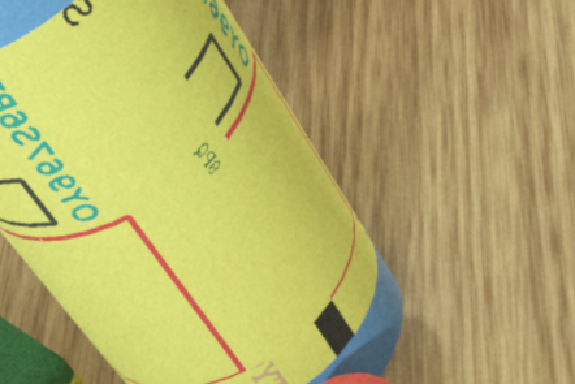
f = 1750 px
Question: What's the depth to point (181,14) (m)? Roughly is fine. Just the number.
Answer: 0.34

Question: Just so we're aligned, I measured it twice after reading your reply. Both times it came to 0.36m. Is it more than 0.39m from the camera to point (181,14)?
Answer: no

